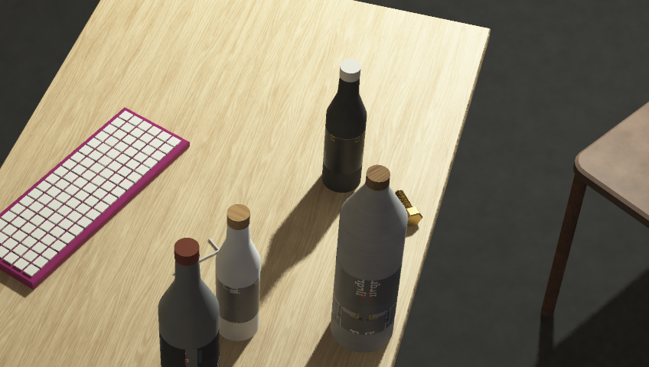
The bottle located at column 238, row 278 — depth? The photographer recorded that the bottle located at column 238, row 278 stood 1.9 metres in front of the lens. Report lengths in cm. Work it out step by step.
Distance from the camera ≈ 190.0 cm, as given
Answer: 190.0 cm
